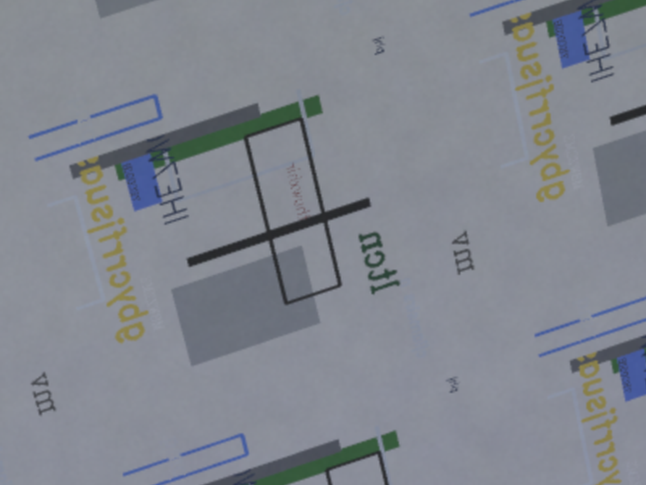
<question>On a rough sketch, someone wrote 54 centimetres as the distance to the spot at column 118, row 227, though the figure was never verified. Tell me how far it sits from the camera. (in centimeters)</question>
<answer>~61 centimetres</answer>
